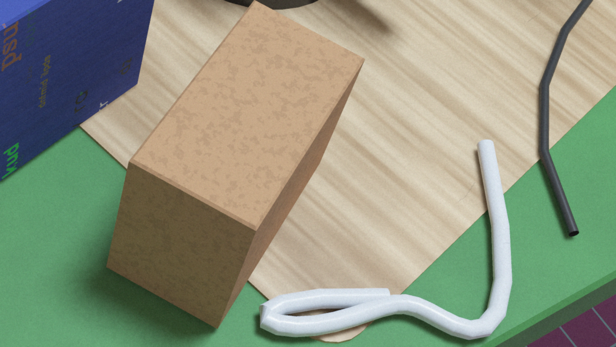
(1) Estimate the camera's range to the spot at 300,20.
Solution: The spot at 300,20 sits 43.2 cm from the camera.
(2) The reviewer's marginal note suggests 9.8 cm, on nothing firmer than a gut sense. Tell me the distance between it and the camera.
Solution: Seen from the camera, the spot at 300,20 lies at a depth of 43.2 cm.
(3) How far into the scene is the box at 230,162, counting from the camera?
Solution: In camera coordinates, the box at 230,162 has a depth of 31.2 cm.
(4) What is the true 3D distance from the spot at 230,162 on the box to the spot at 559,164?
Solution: A straight line from the spot at 230,162 on the box to the spot at 559,164 would be 16.1 cm long.
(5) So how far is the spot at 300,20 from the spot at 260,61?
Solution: The spot at 300,20 and the spot at 260,61 are 10 cm apart.
